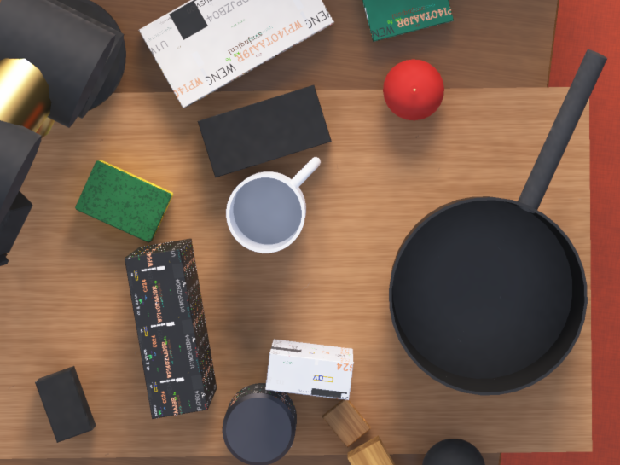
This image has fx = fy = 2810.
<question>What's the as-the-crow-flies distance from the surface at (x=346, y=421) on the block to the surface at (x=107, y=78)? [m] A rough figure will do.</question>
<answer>0.4 metres</answer>
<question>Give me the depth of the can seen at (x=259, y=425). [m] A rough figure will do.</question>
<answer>2.8 metres</answer>
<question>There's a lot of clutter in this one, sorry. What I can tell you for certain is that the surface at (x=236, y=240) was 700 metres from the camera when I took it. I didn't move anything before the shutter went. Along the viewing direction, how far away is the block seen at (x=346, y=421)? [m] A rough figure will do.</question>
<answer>2.9 metres</answer>
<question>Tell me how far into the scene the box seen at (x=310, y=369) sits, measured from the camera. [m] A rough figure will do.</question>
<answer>2.8 metres</answer>
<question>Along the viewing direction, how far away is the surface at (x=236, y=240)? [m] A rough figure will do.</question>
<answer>About 2.9 metres, going by the photo. Is 700 metres a typo?</answer>
